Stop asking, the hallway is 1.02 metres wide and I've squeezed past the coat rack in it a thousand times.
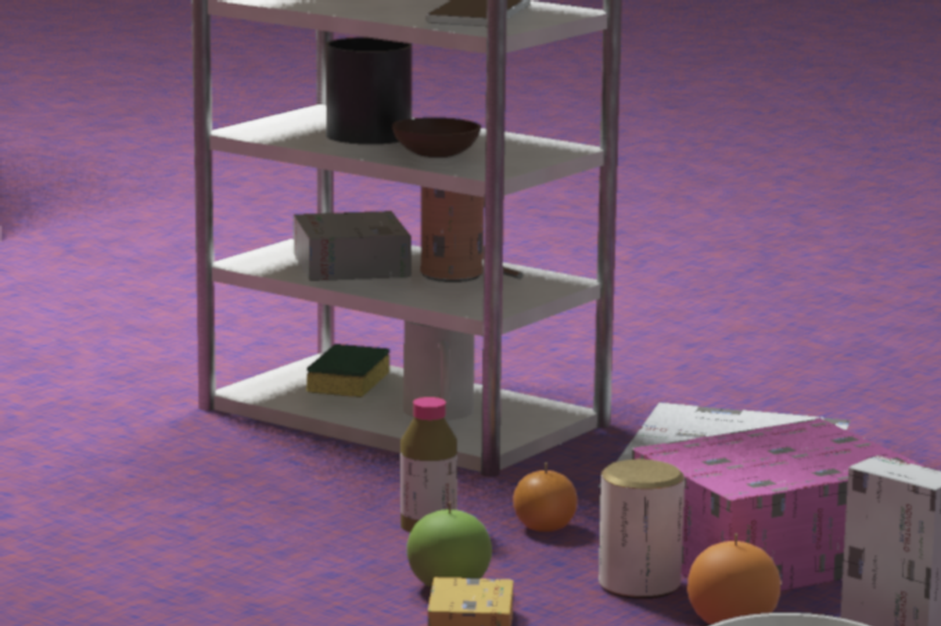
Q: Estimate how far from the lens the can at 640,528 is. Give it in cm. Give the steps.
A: Actual span: about 12.4 cm
Opposite edges: (638, 599), (643, 460)
Span in pixels = sqrt((643 - 638)^2 + (599 - 460)^2) = 139 px
Focal length: about 2930 px
Distance = focal length * actual span / span in pixels = 2930 * 12.4 / 139 = 261.4 cm
